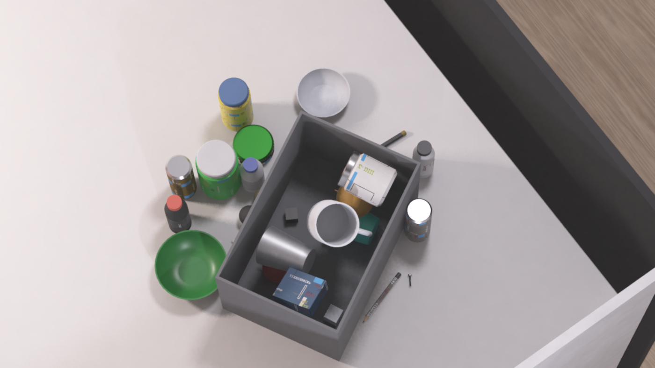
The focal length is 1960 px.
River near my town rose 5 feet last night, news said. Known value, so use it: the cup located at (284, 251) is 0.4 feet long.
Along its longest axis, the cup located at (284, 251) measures 0.4 feet.
